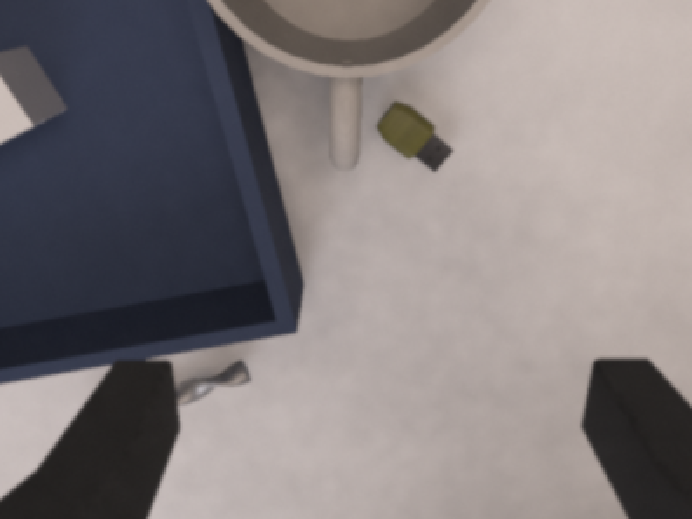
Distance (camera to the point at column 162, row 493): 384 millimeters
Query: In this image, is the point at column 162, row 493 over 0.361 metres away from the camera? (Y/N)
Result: Y.
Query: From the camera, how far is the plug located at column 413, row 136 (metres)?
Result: 0.284 metres.
